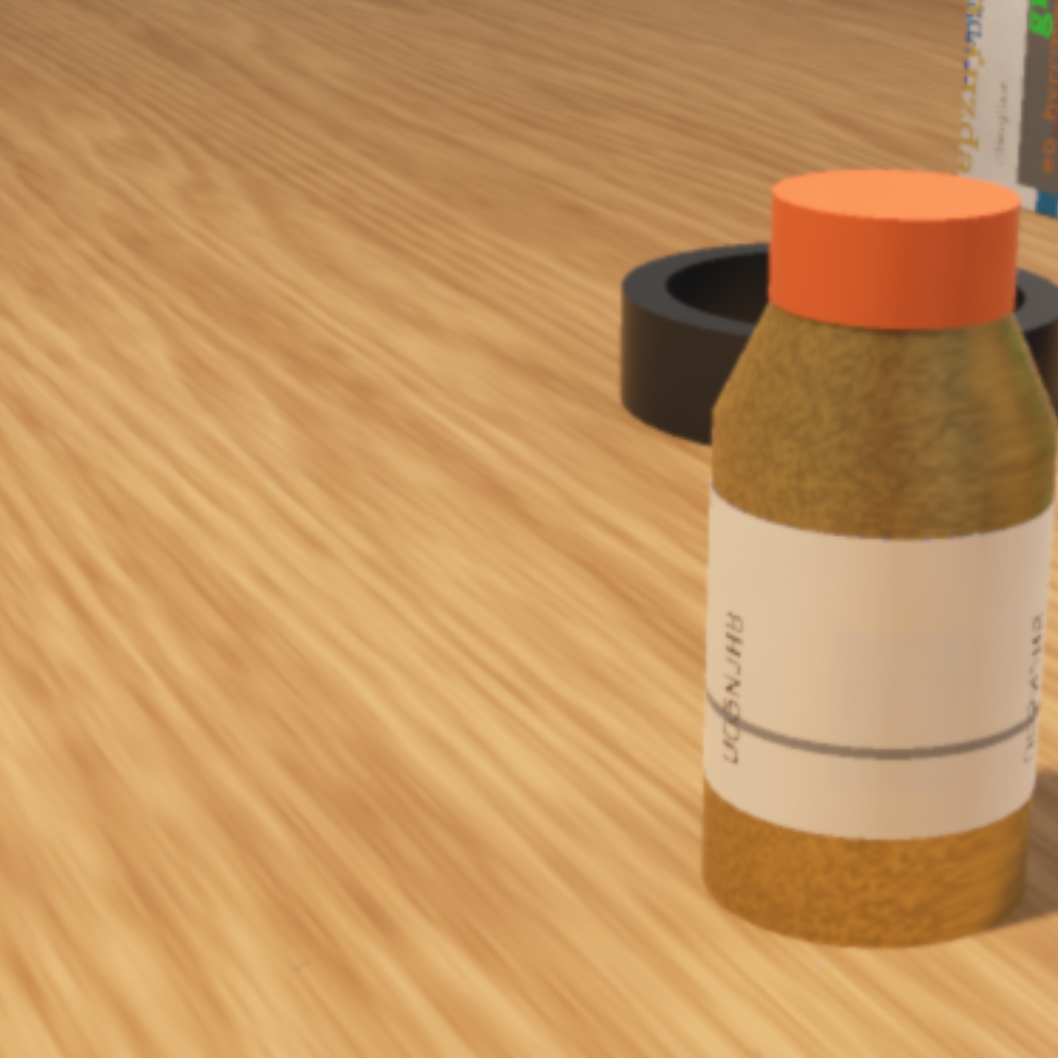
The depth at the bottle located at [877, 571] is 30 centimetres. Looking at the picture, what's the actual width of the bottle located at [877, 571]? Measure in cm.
3.9 centimetres wide.
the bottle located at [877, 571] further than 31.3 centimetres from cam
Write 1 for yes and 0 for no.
0
